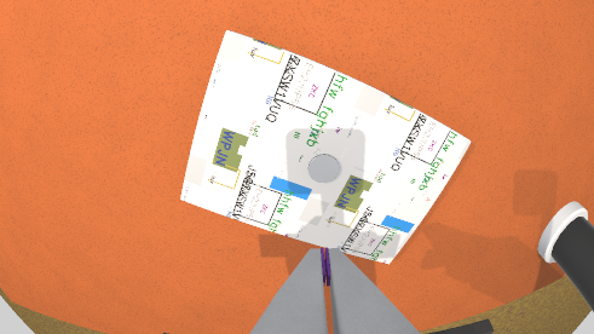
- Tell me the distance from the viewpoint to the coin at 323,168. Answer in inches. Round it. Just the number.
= 7
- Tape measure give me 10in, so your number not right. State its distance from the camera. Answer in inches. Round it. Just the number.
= 10
